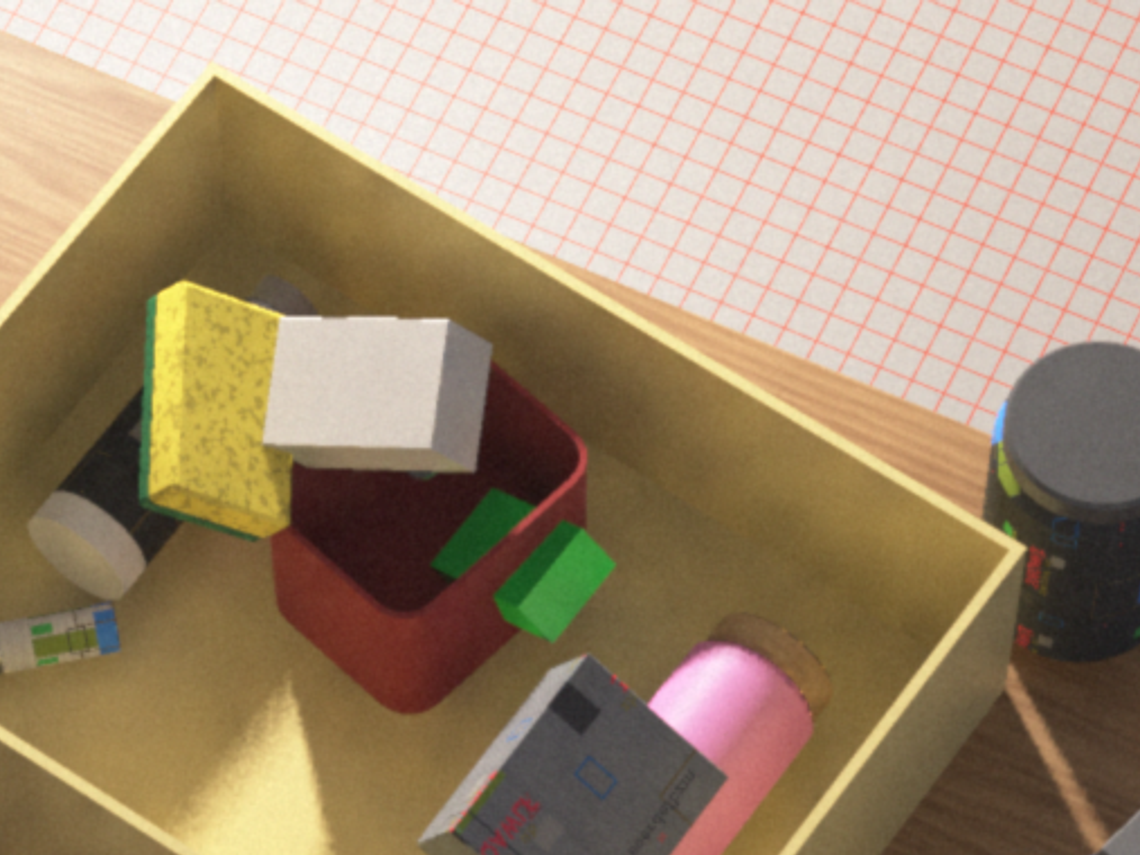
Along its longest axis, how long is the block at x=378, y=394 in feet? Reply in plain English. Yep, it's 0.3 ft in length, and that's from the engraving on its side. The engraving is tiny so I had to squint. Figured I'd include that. You said it's 0.3 ft.
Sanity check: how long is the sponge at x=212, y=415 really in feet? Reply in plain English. 0.3 ft.
